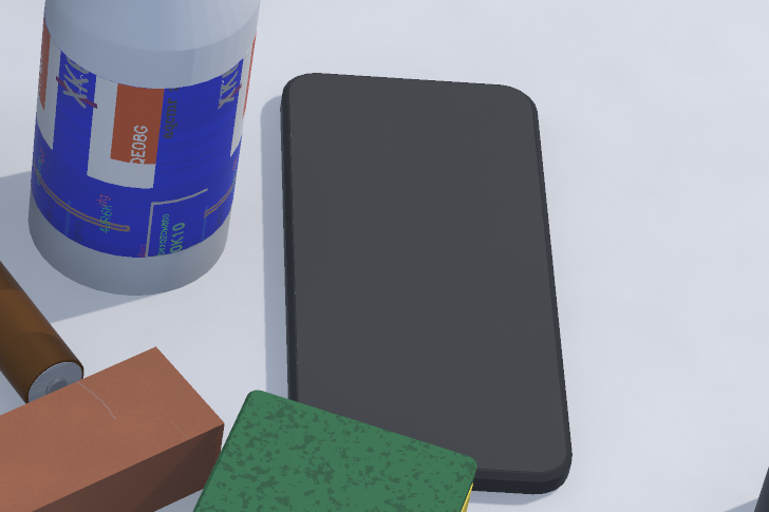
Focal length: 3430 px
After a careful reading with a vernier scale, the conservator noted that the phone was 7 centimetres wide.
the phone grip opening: 7 centimetres.
